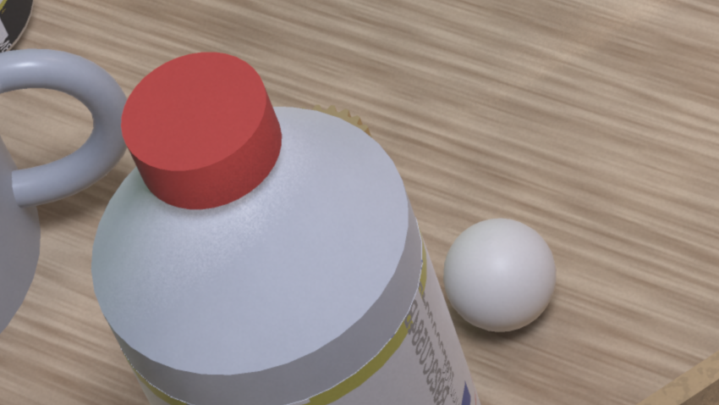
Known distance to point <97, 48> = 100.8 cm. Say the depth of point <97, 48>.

100.8 cm

